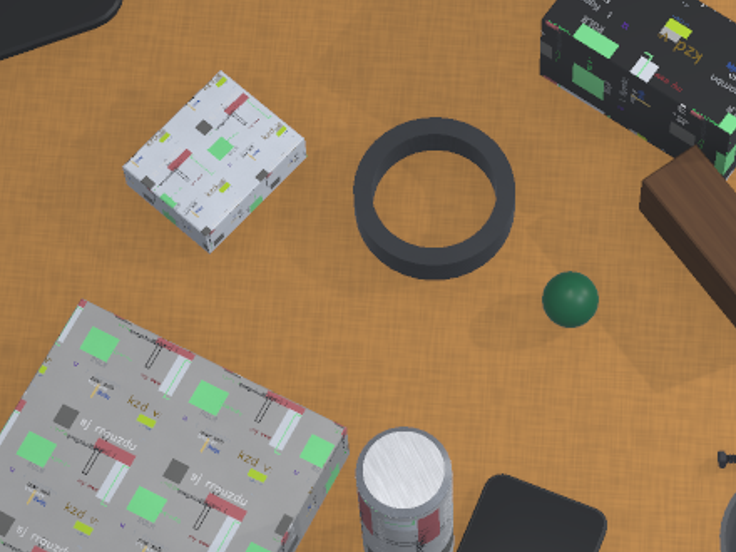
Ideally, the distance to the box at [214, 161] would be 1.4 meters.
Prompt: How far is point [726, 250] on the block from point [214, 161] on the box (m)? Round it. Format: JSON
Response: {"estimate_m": 0.3}

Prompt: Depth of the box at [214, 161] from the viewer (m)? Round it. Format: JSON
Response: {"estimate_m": 1.9}

